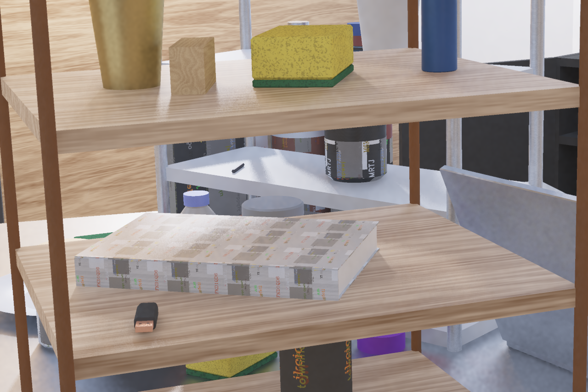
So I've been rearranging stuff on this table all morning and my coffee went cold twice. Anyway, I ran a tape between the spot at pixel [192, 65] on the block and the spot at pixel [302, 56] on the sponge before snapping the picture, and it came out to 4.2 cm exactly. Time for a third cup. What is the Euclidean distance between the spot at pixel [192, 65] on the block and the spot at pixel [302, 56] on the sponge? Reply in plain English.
Straight-line distance, the spot at pixel [192, 65] on the block to the spot at pixel [302, 56] on the sponge: 4.2 cm.
